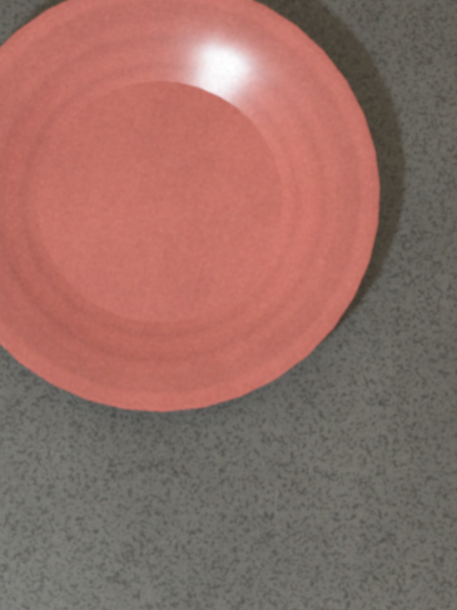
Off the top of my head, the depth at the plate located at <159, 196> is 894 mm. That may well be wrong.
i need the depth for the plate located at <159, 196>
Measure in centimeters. 111.5
